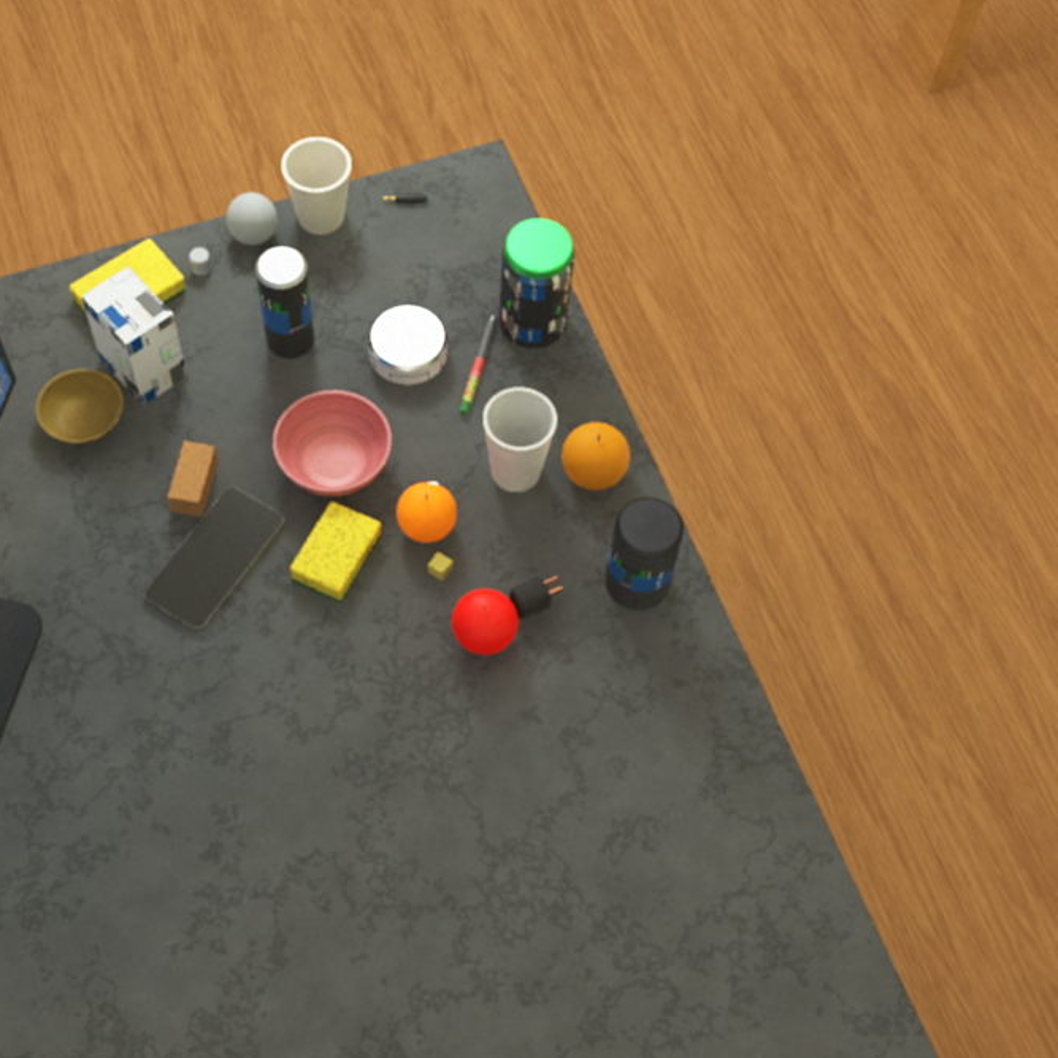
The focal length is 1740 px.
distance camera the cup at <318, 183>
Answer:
1.97 m
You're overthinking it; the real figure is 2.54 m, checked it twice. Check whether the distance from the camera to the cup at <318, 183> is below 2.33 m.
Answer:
no
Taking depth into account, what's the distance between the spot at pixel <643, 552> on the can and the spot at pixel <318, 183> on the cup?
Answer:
0.81 m
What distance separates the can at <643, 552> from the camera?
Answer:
2.14 m
